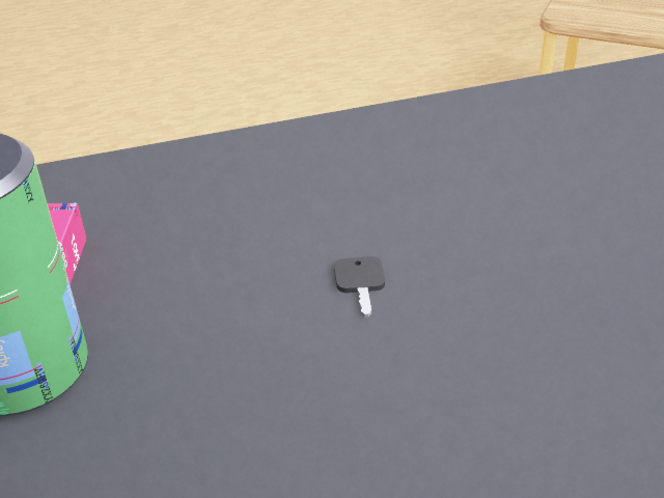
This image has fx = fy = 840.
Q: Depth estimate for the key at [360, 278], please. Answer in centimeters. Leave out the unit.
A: 47
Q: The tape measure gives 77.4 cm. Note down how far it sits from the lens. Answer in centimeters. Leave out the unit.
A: 77.4
